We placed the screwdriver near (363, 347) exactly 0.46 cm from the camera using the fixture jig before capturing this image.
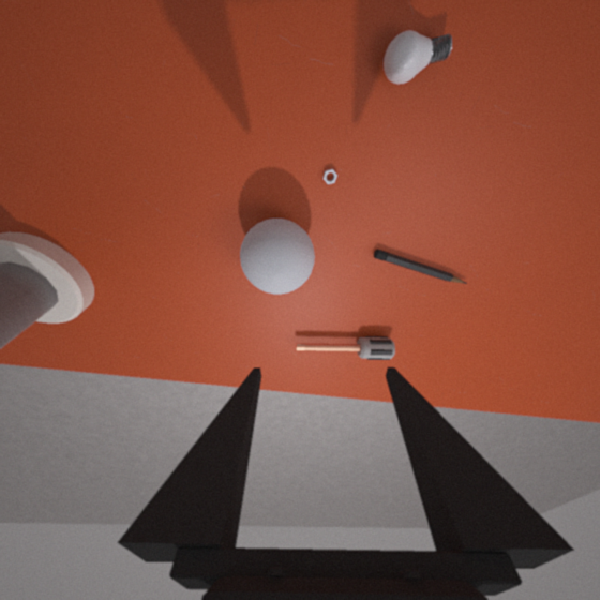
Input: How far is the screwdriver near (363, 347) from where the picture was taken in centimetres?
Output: I think there's been a mix-up: it looks like 28.6 cm, not 0.46 cm.
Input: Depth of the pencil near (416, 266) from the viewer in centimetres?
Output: 24.1 cm
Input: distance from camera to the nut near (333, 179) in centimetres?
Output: 19.8 cm
